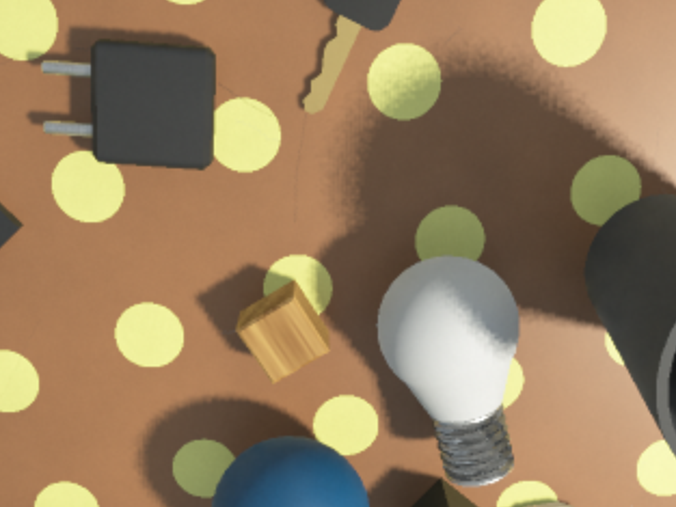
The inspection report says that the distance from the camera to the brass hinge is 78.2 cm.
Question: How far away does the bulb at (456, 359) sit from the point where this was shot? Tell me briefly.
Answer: Seen from the camera, the bulb at (456, 359) lies at a depth of 29.5 cm.

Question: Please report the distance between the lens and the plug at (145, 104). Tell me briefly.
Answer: The distance between the lens and the plug at (145, 104) is 30.7 cm.

